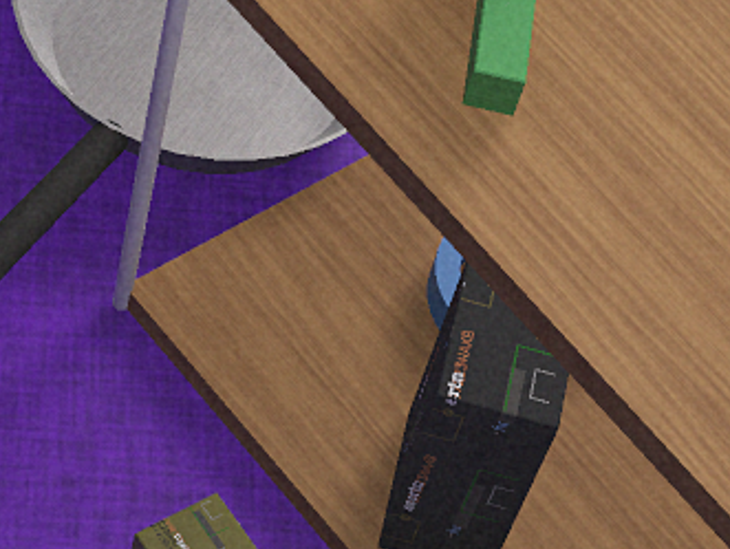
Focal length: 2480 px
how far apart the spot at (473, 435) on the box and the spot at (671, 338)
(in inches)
6.9 inches
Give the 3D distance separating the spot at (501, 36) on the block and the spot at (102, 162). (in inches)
13.9 inches
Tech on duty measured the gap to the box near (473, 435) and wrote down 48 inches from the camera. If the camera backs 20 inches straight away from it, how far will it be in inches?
68 inches
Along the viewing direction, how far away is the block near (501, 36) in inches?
44.2 inches
